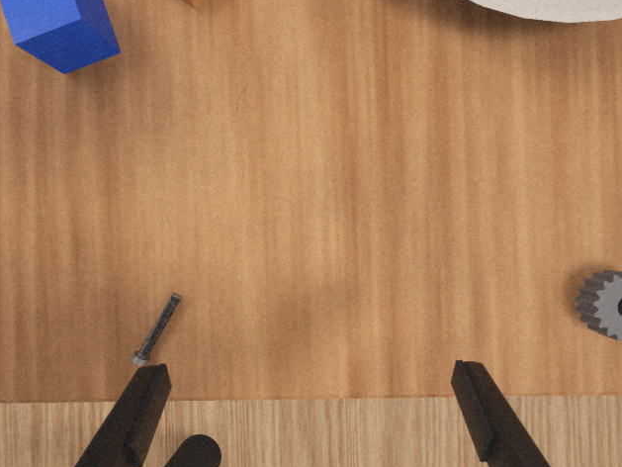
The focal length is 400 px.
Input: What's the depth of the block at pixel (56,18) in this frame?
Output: Depth: 13.2 cm.
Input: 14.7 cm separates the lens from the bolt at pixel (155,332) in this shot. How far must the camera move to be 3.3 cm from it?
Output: That would be 11.4 cm.
